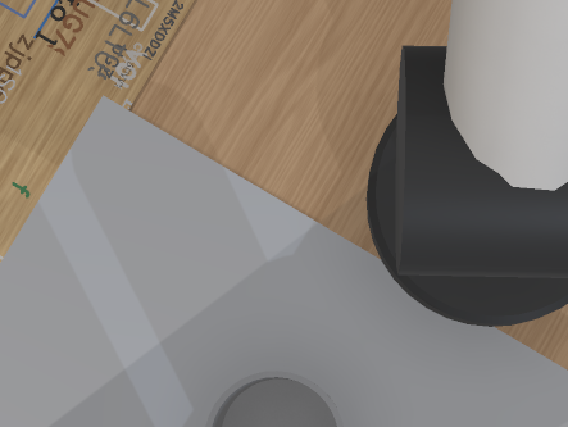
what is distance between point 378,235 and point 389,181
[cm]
2.8
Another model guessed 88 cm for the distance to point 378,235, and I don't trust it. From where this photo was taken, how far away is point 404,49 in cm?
69.7
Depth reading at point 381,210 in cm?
83
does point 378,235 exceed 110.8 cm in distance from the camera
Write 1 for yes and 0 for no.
0
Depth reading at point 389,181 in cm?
83.1
